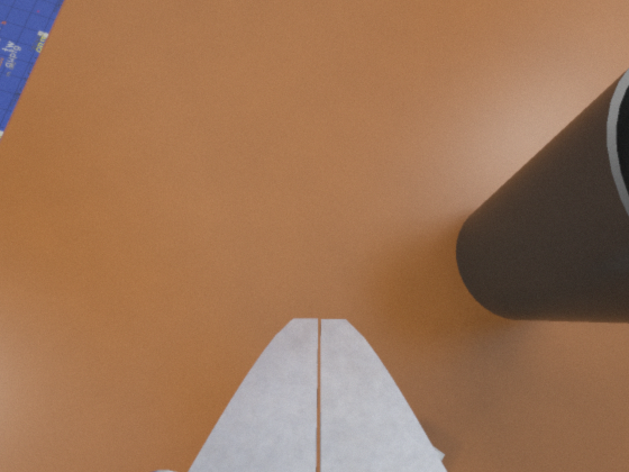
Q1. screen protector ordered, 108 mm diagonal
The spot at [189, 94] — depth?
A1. 235 mm

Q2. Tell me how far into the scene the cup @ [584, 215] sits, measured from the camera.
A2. 144 mm

